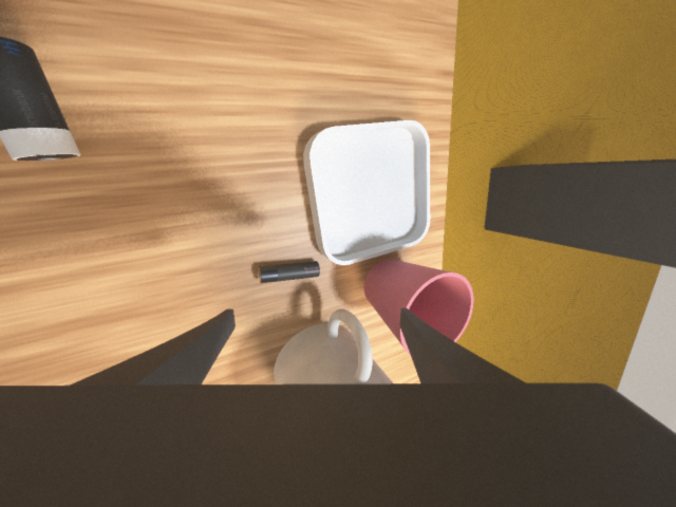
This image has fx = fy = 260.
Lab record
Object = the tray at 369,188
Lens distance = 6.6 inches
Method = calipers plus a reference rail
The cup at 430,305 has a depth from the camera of 7.2 inches.
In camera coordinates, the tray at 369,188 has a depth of 6.6 inches.
